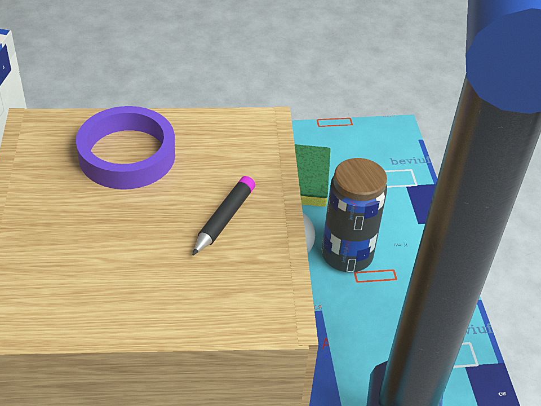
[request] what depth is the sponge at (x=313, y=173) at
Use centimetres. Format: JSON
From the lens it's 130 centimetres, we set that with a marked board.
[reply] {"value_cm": 130}
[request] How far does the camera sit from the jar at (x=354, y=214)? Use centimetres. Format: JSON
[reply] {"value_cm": 111.5}
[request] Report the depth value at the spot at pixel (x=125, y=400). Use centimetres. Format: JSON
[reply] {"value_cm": 78.2}
